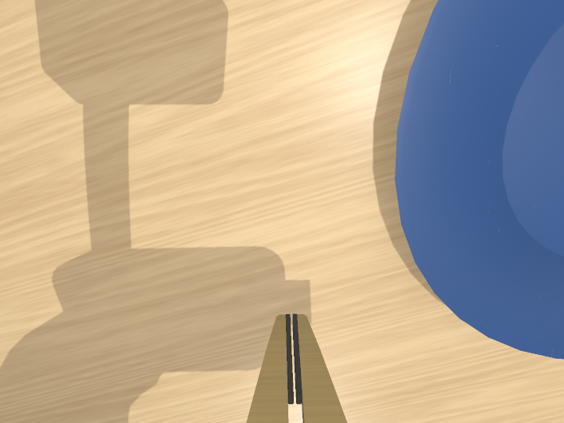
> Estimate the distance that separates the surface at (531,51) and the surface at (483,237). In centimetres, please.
7
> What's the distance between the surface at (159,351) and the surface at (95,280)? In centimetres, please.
4.9
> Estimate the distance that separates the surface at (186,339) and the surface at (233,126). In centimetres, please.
10.9
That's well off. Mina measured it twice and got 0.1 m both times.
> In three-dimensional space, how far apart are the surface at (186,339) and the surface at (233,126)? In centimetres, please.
10
